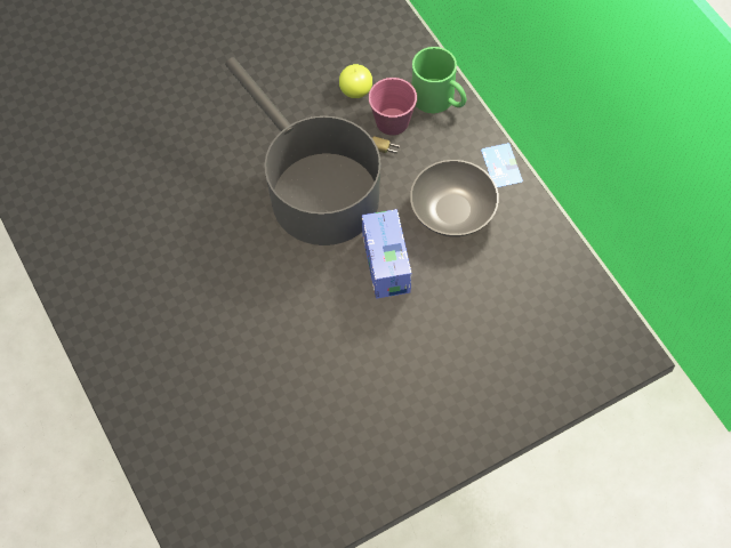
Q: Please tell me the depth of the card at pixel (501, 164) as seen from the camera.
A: 7.3 feet
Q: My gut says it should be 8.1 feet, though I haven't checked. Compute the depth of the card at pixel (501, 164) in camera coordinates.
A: 7.3 feet
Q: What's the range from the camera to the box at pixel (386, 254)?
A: 6.8 feet
